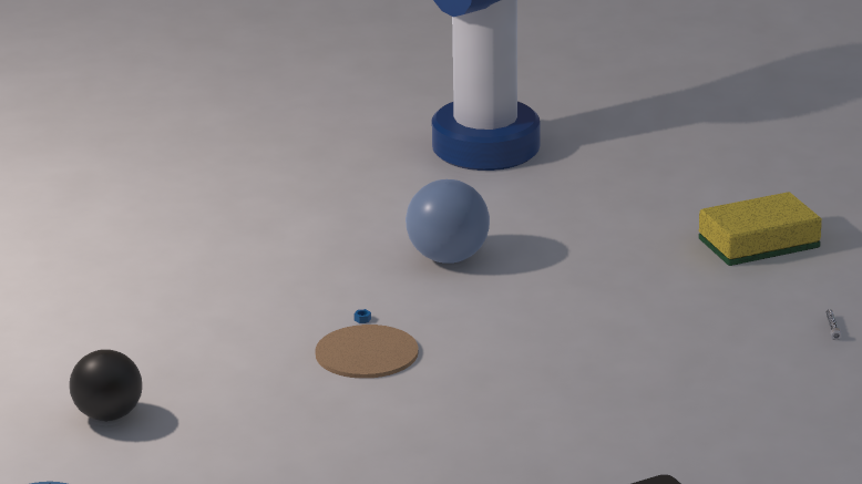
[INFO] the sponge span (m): 0.11
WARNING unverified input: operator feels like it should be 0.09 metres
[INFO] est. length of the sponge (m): 0.11
